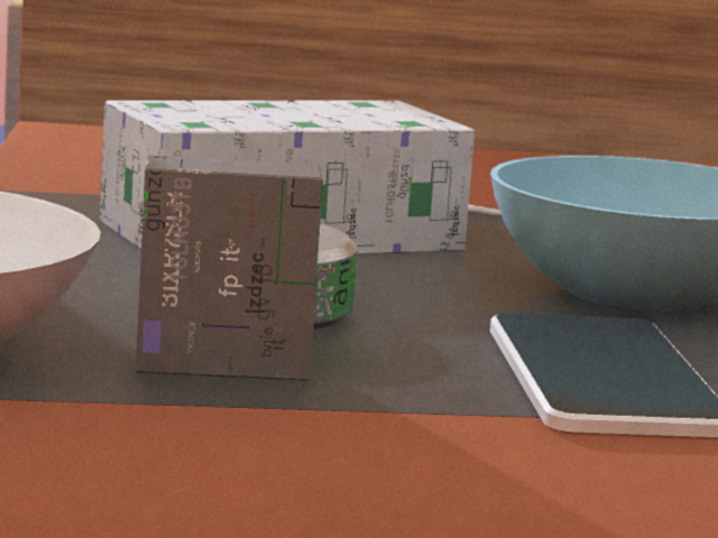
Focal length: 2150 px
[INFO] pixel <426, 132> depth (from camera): 108.9 centimetres
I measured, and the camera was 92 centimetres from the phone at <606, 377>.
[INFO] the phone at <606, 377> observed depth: 92 centimetres
